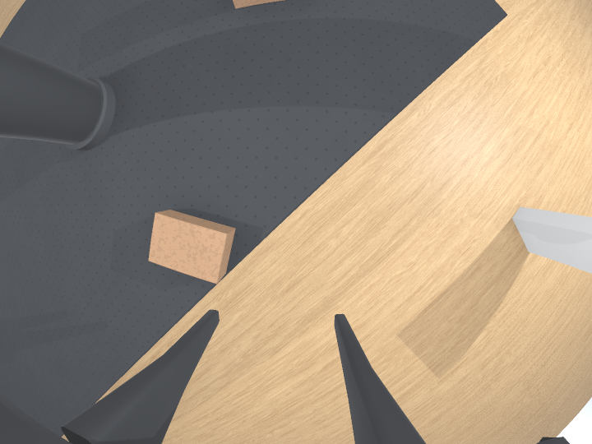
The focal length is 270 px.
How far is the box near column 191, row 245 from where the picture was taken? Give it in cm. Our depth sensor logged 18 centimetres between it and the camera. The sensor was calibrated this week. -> 18
